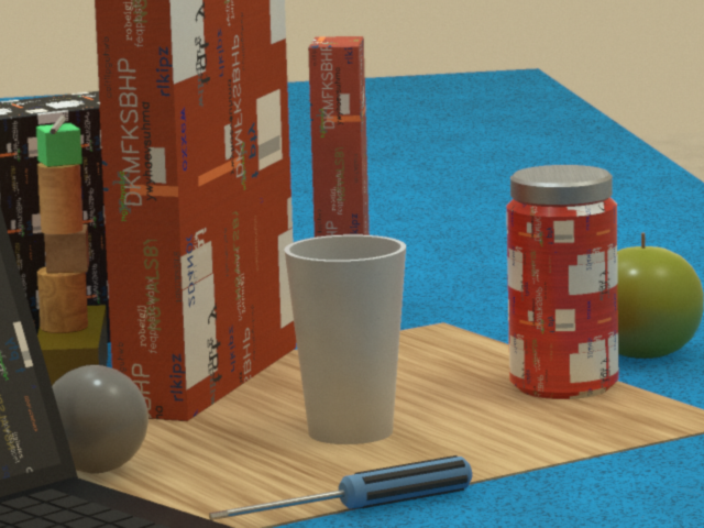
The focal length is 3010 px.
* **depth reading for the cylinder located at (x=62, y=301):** 1.9 m.
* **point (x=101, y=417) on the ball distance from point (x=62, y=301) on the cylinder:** 0.2 m.
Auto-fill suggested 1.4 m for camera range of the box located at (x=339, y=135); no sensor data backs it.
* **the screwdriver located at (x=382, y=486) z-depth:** 1.7 m.
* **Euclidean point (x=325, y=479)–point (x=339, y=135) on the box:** 0.4 m.
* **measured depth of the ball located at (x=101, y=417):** 1.7 m.
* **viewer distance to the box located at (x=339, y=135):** 2.1 m.
